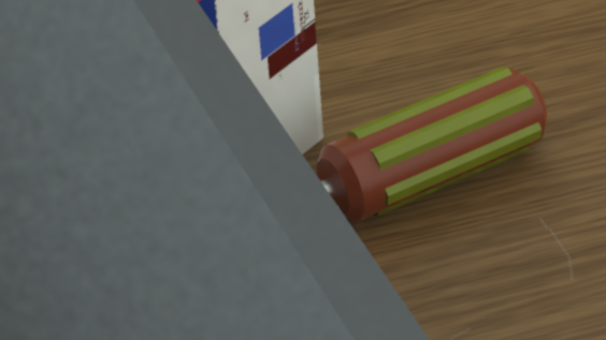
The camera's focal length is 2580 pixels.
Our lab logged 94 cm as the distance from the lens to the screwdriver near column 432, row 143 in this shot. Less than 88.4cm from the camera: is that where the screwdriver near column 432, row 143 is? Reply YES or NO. NO
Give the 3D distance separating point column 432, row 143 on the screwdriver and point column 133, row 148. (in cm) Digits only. 36.8
